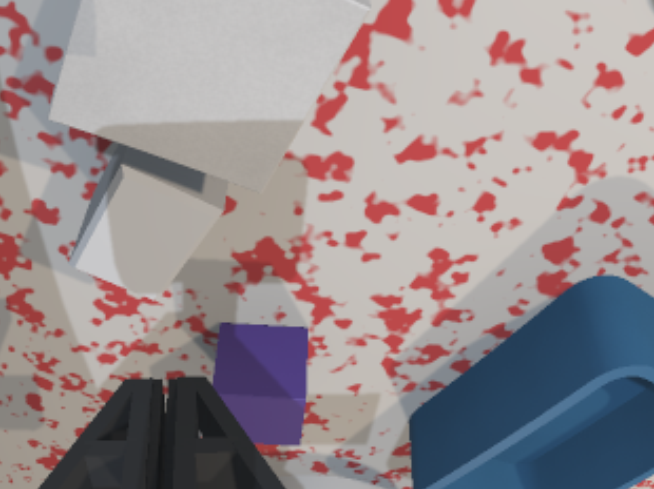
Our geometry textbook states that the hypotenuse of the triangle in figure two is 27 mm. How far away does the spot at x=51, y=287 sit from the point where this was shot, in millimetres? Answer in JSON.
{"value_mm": 193}
